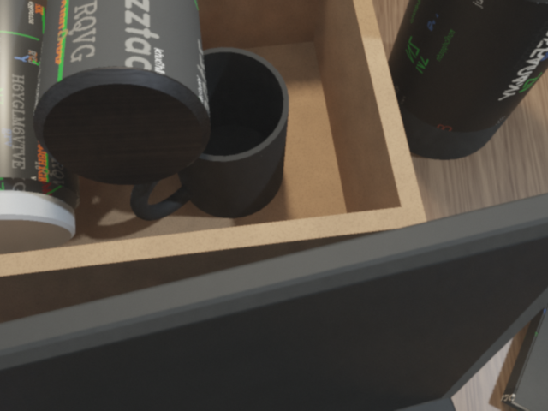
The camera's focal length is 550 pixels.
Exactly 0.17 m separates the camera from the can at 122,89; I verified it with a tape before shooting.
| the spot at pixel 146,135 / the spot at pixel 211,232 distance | 0.04 m |
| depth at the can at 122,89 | 0.17 m |
